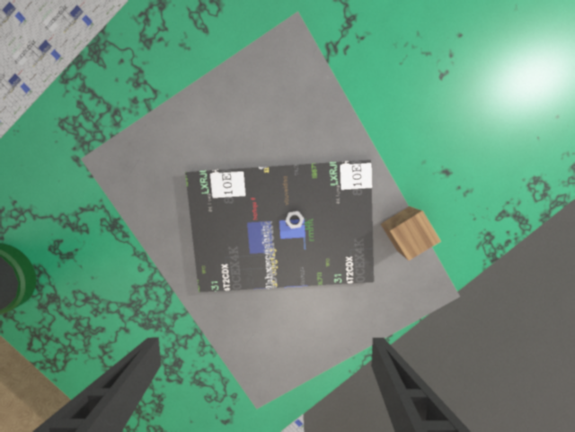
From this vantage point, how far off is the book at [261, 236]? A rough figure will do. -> Depth: 0.4 m.
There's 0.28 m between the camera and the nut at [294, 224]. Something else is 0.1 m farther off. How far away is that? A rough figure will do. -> Going by the figure you gave, it's 0.38 m.
